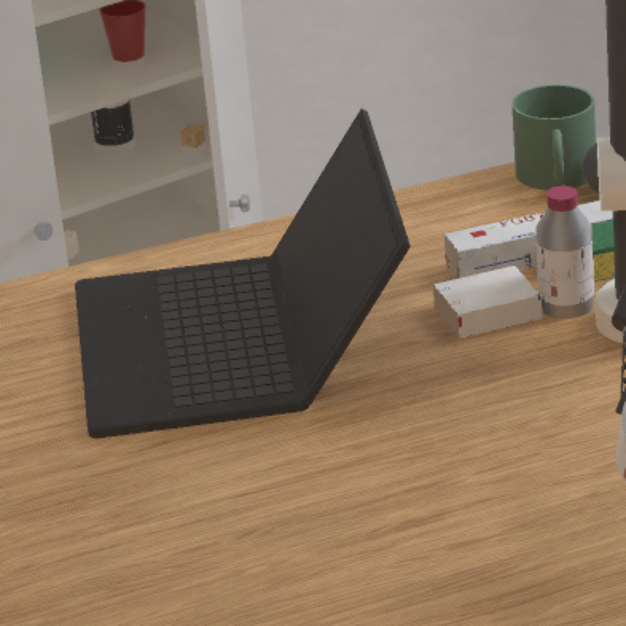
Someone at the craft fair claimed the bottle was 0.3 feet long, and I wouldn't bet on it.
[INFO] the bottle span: 0.4 feet
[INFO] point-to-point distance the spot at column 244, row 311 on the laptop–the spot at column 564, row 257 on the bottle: 1.1 feet
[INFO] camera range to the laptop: 9.1 feet
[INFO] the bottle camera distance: 9 feet
